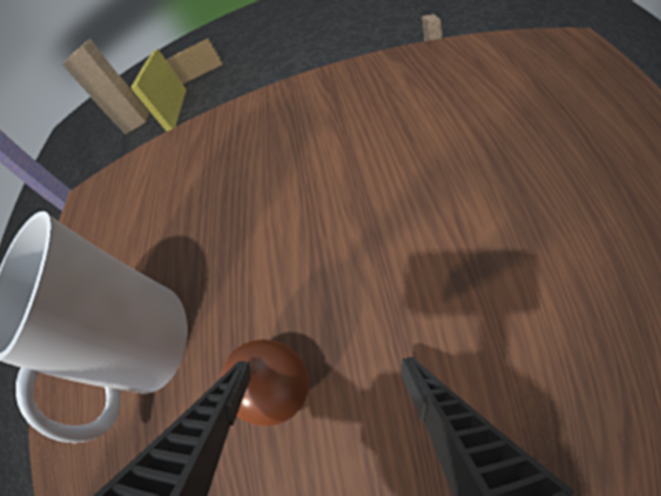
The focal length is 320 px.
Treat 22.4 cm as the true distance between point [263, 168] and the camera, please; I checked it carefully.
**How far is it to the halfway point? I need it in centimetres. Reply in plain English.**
It works out to 11.2 cm.

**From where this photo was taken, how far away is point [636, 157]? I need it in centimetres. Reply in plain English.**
The z-distance from the camera to point [636, 157] is 14.8 cm.

